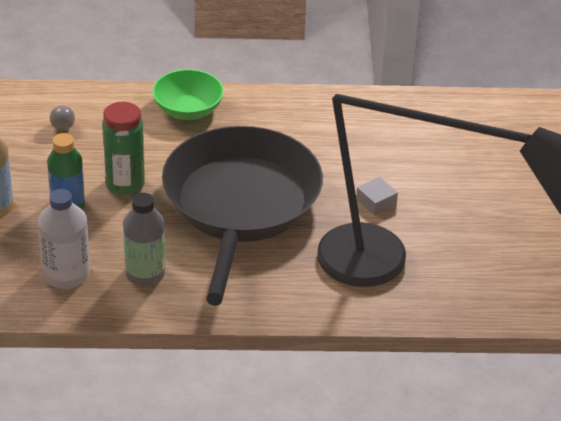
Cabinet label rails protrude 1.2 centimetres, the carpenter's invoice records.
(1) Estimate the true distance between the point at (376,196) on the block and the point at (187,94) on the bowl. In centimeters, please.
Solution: 40 centimetres
